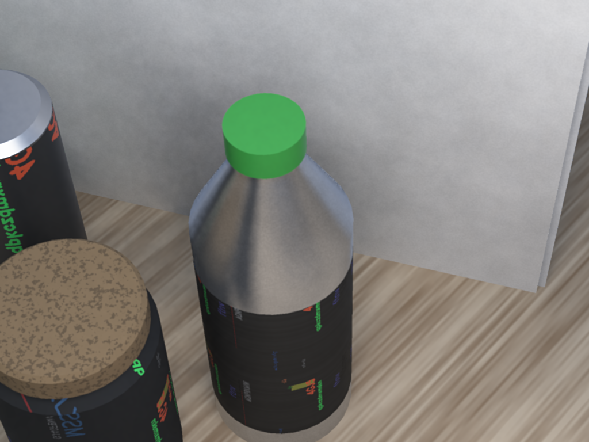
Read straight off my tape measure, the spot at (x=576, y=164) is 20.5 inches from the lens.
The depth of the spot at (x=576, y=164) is 20.5 inches.
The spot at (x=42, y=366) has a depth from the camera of 14.2 inches.
